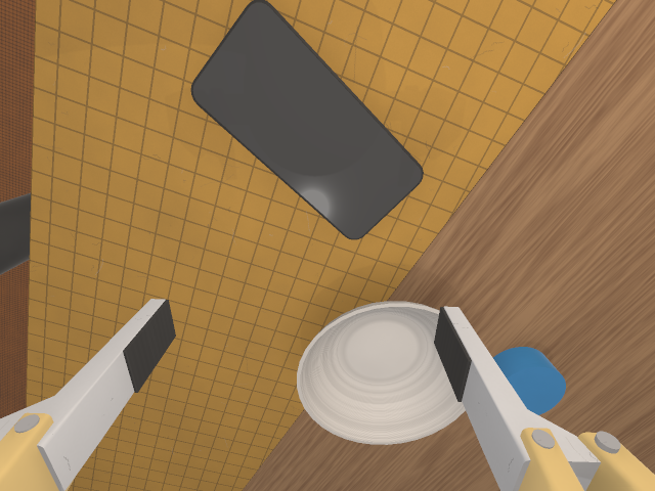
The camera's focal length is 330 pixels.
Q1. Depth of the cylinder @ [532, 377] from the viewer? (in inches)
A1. 11.2

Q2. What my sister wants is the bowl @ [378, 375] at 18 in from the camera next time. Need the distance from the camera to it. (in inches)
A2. 12.2

